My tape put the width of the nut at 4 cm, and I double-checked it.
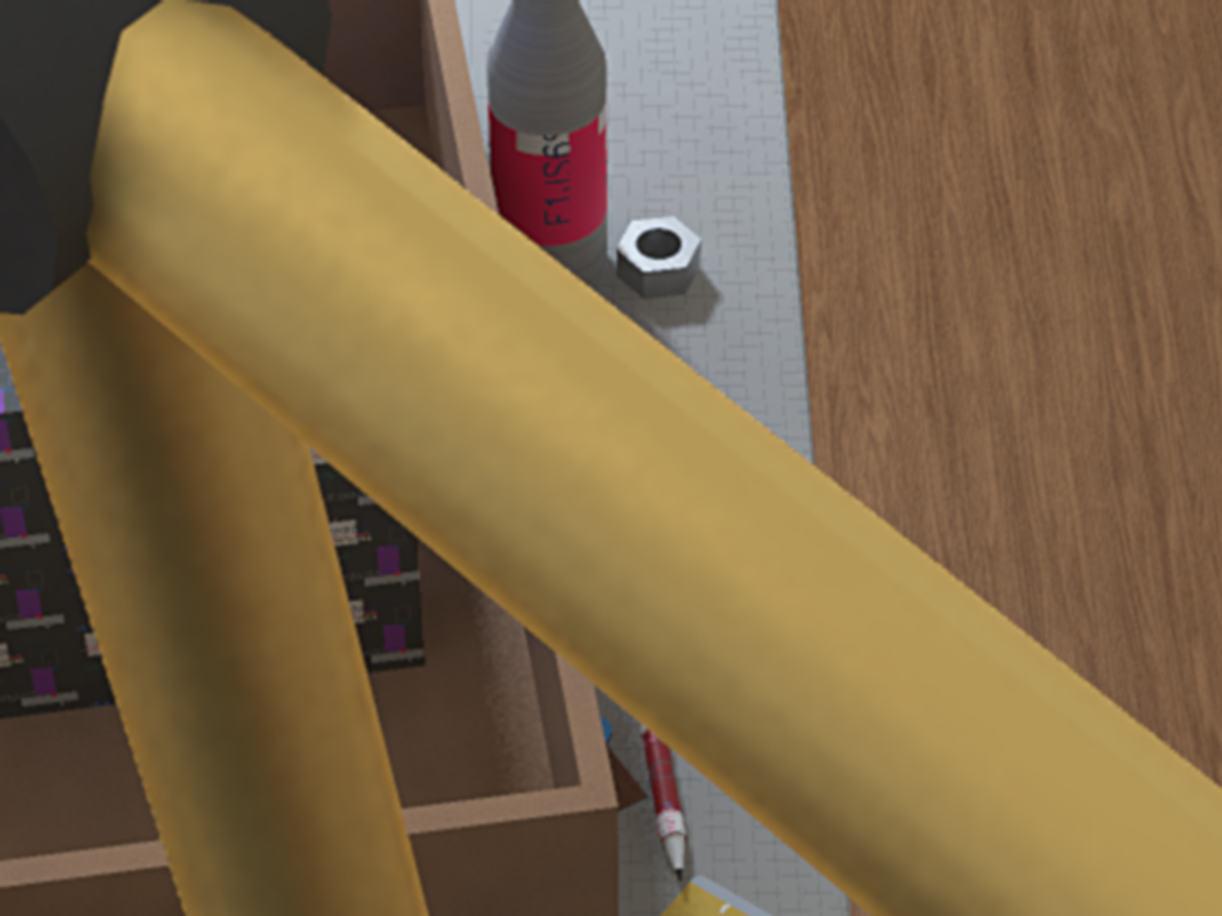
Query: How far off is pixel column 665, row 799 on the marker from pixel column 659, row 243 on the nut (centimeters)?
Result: 35 cm
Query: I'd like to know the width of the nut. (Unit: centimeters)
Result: 4 cm
